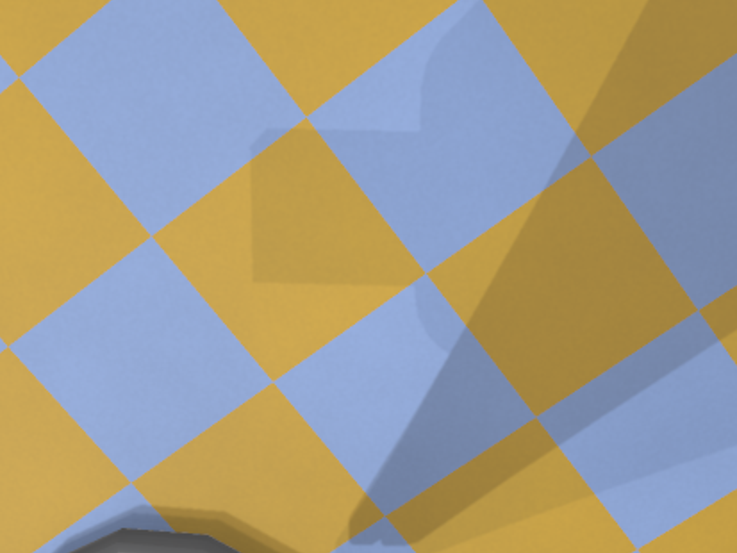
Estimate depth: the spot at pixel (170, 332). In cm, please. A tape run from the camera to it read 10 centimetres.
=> 10 centimetres
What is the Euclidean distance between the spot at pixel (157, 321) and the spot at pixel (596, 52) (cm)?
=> 6.3 centimetres
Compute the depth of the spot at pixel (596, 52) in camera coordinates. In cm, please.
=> 9.1 centimetres
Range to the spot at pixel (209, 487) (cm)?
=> 10.7 centimetres
